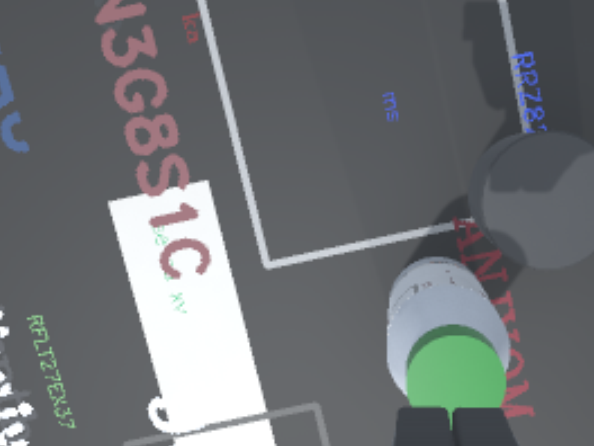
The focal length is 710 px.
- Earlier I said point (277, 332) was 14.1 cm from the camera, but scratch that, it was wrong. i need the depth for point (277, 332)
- 32.6 cm
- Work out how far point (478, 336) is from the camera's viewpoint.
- 20.7 cm
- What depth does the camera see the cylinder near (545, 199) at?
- 25.6 cm
